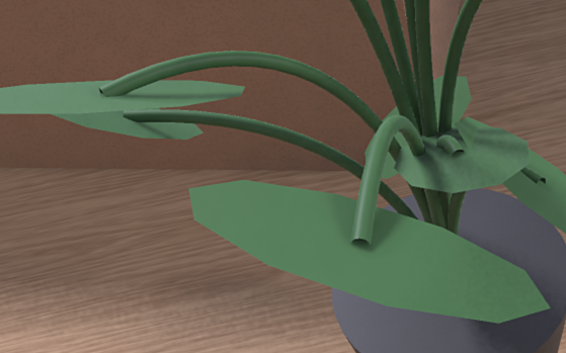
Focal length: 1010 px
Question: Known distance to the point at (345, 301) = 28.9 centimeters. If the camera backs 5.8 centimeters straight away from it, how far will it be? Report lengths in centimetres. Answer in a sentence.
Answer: That comes to 34.7 centimeters.

